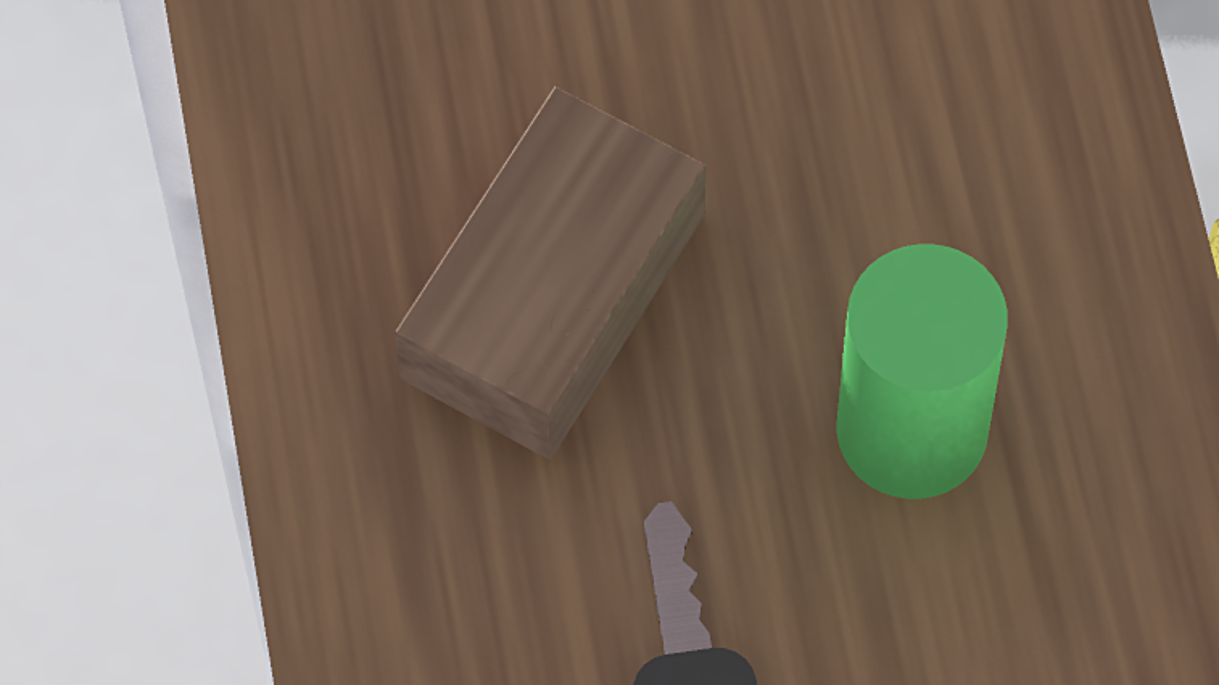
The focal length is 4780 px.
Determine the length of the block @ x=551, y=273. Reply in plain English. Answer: Somewhere around 5.9 cm.
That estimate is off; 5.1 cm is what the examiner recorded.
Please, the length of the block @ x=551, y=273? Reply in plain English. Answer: 5.1 cm end to end.
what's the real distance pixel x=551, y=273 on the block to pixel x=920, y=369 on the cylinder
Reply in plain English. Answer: It comes to 6.5 cm.
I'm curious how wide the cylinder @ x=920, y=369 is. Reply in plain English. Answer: 2.3 cm wide.
